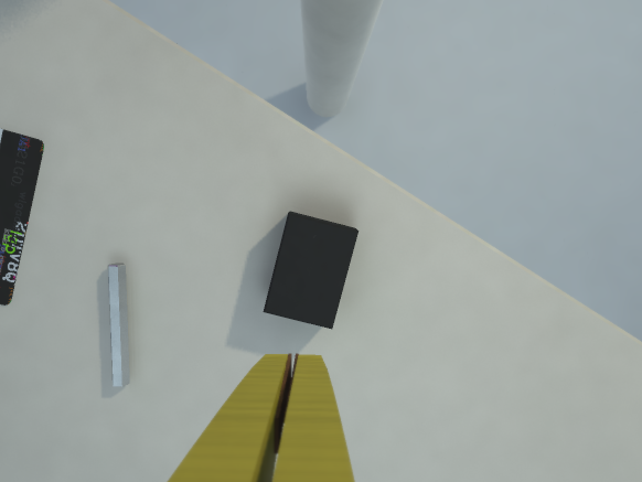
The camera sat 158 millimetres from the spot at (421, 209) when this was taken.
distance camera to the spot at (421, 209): 158 millimetres
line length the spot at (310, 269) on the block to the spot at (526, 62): 694 millimetres
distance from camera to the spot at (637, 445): 169 millimetres
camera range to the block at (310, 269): 145 millimetres
